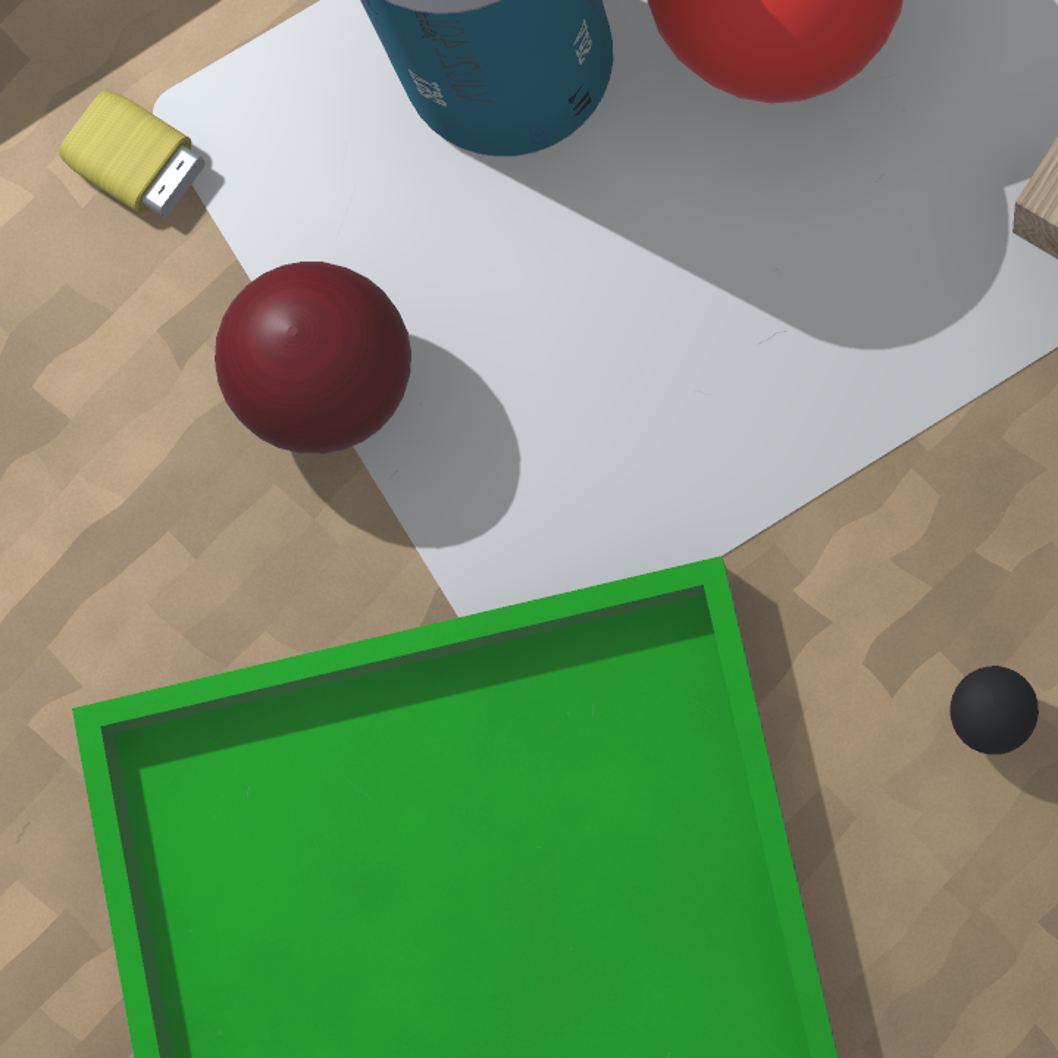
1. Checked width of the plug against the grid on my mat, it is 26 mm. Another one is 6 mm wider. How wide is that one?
Going by the figure you gave, it's 32 mm.
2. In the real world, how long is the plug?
It's 37 mm long.
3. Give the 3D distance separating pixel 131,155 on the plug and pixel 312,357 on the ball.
It comes to 105 mm.
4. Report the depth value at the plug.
The depth is 825 mm.
